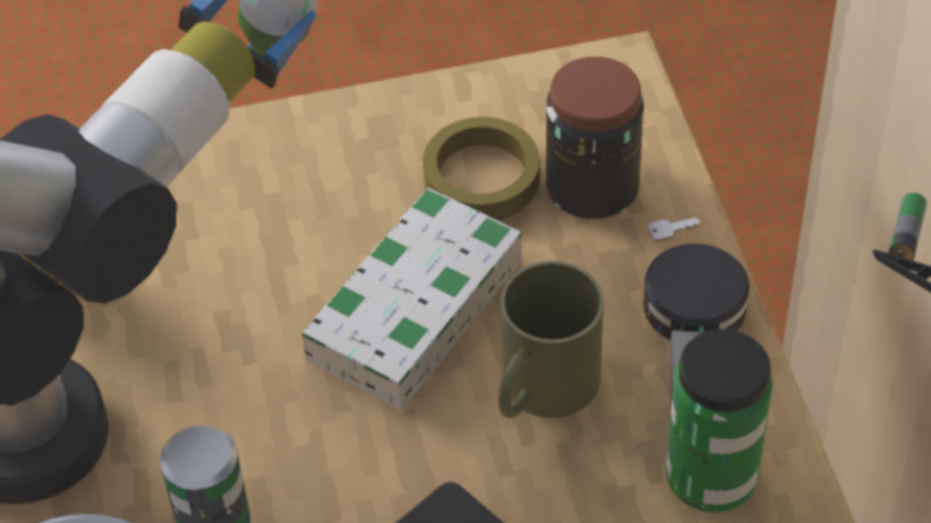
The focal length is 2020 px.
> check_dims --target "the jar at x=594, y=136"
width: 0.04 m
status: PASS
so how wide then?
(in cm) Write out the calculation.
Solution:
True span = 4.0 cm (from the question)
No estimate is needed, so the answer is 4.0 cm.
